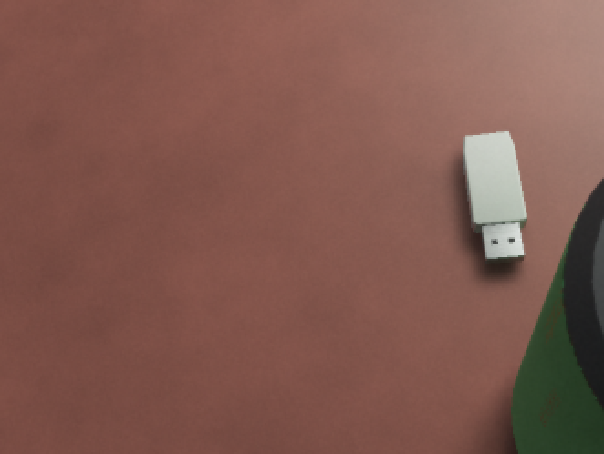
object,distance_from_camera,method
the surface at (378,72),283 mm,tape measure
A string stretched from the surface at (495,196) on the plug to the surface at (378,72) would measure 71 mm.
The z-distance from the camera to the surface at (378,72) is 283 mm.
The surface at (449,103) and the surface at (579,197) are 57 mm apart.
